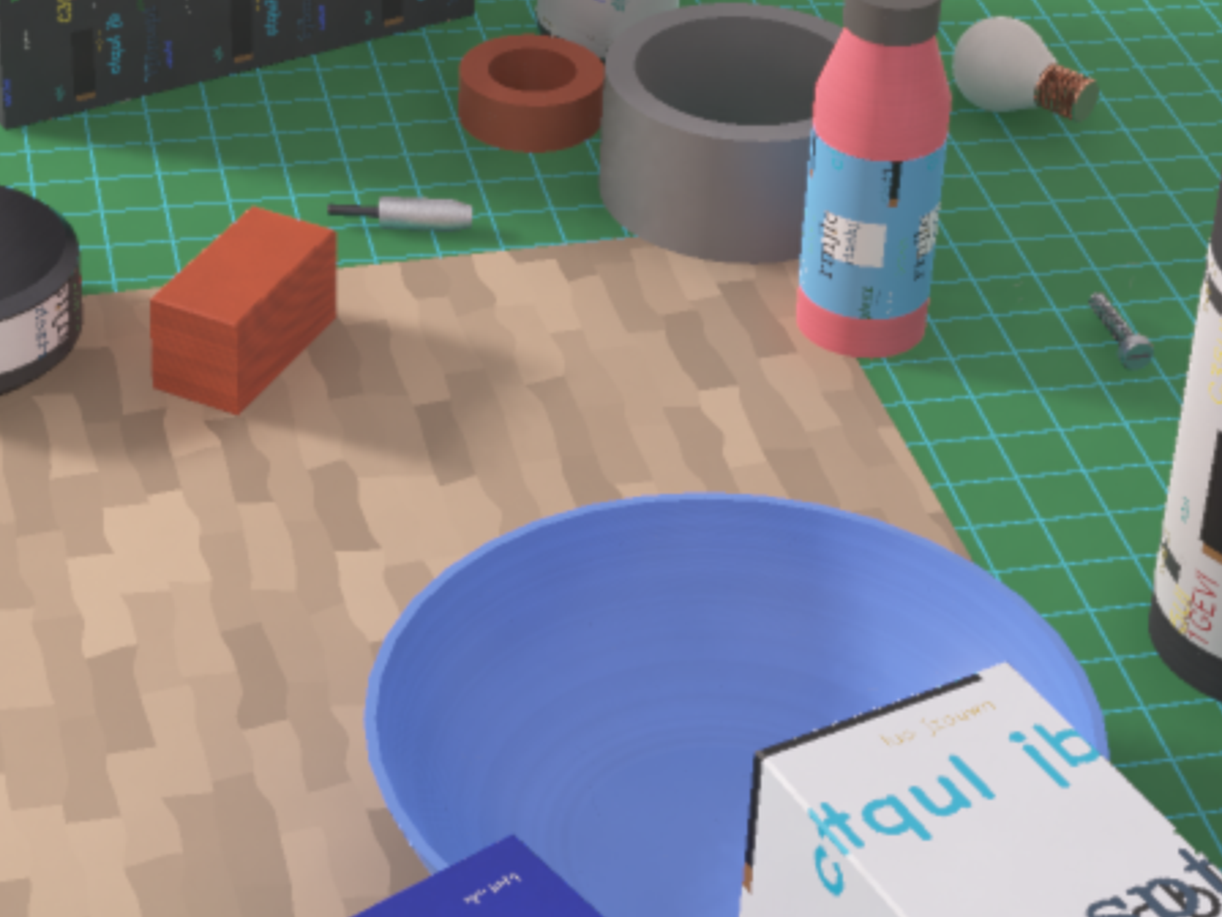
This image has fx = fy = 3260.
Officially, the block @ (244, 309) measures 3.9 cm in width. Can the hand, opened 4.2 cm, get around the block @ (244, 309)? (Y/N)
Y.
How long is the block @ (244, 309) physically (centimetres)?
6.6 cm.
